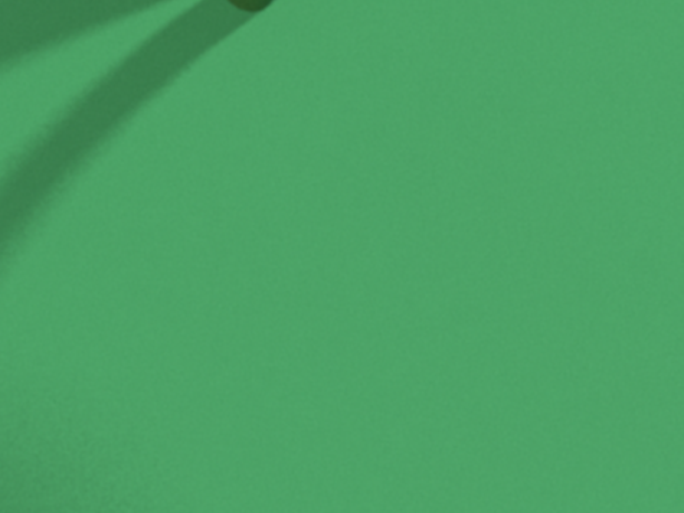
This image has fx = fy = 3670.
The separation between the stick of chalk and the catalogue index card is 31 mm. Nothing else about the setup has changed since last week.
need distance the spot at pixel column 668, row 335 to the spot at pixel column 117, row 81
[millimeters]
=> 47 mm
